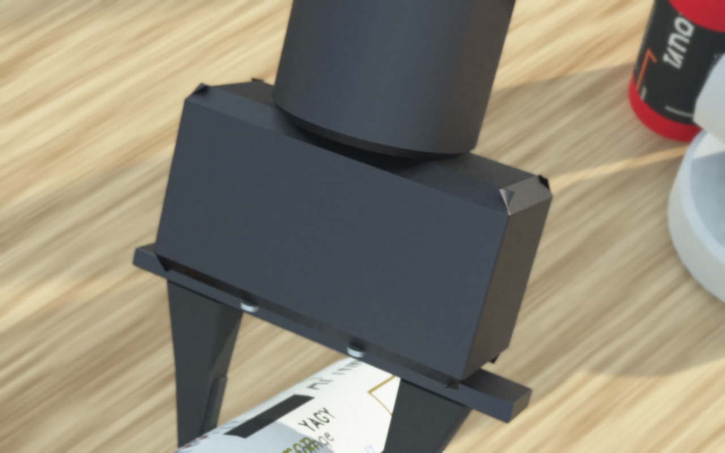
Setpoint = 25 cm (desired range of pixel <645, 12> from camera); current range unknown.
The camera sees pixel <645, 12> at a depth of 73 cm.
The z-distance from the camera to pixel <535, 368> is 61 cm.
